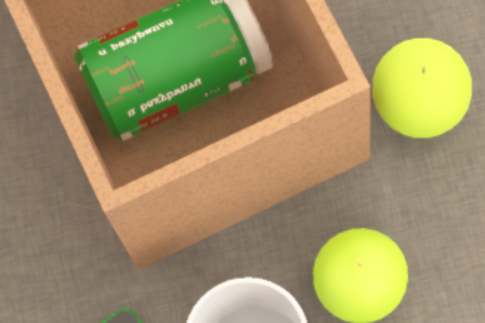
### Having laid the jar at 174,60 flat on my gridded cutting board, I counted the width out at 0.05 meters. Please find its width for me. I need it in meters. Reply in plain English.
According to the information above, 0.05 m.

